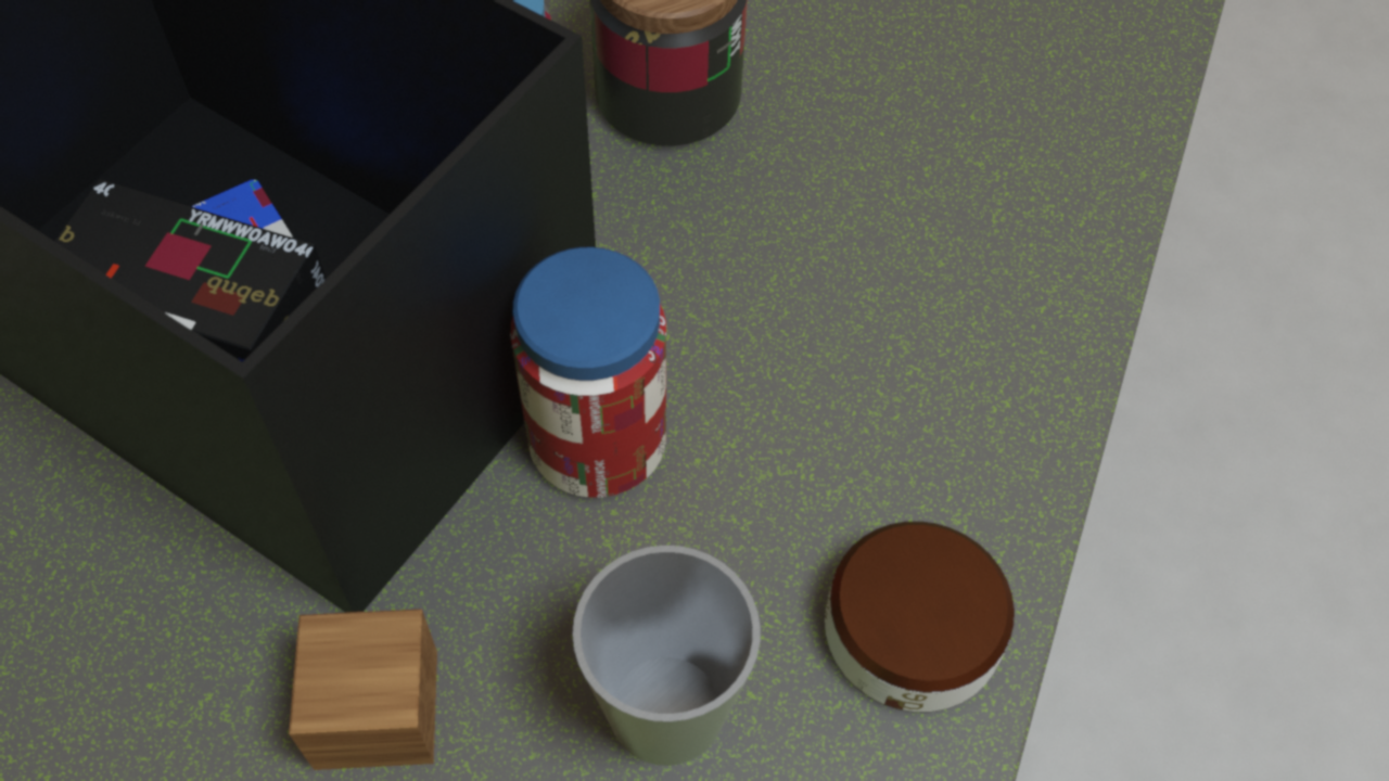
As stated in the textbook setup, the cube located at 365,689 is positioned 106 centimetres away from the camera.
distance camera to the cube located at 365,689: 106 centimetres
